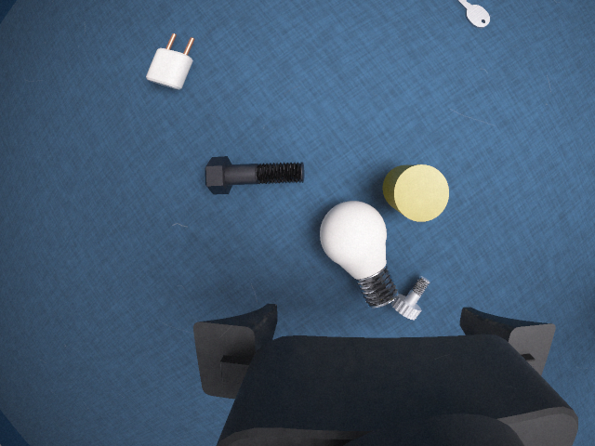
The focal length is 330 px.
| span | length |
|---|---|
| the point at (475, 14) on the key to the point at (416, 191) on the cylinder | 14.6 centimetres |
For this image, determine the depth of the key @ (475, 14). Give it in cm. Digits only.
17.6
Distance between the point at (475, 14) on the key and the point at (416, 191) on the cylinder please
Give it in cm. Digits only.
14.6
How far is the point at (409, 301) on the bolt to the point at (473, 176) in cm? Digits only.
9.6
